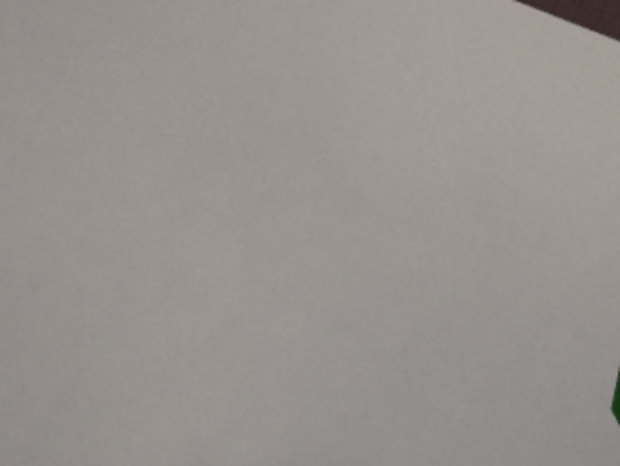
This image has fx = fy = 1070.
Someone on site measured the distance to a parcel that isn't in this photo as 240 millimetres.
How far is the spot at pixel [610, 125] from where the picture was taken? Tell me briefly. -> About 196 millimetres.
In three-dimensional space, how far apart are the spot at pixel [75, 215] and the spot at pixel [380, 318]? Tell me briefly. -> It's about 54 millimetres.
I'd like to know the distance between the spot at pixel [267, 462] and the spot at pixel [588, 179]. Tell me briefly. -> roughly 75 millimetres
